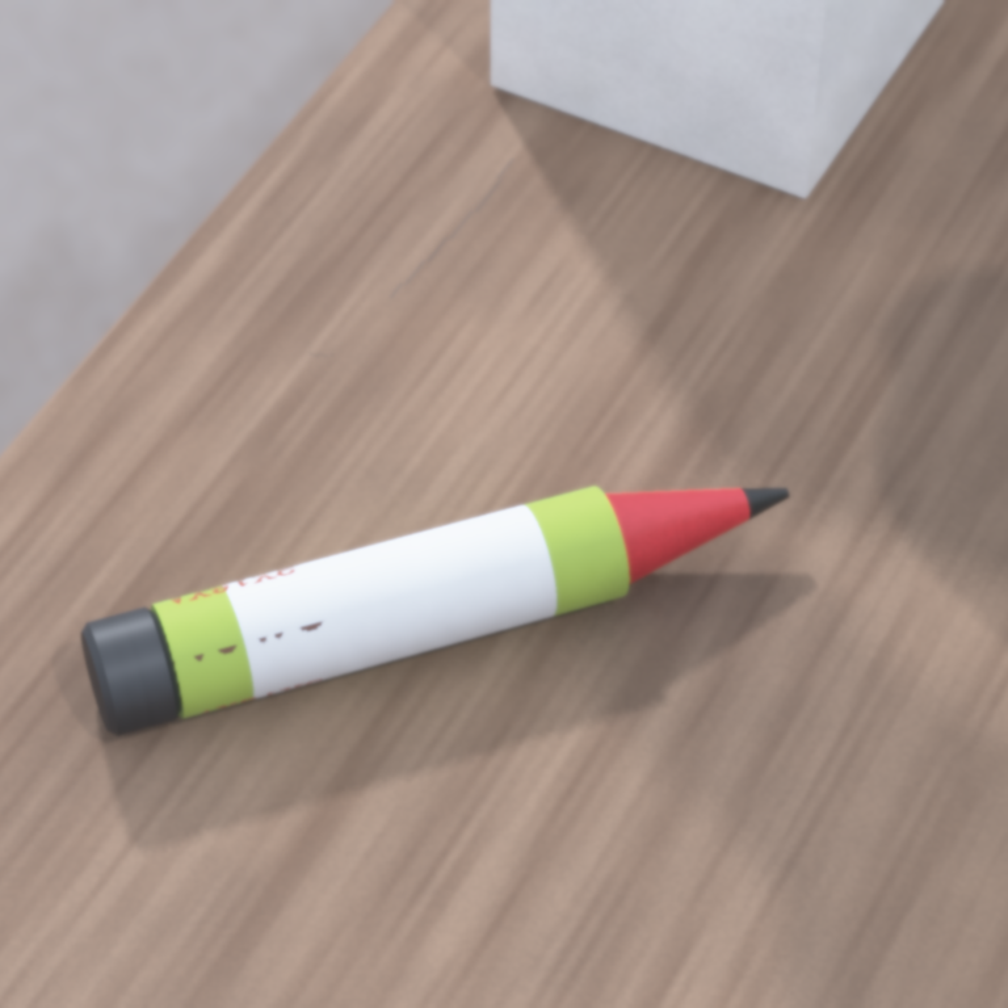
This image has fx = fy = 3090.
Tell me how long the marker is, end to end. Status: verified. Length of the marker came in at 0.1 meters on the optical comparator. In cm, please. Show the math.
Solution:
Real span = 10.0 cm (from the question)
So the length is 10.0 cm.
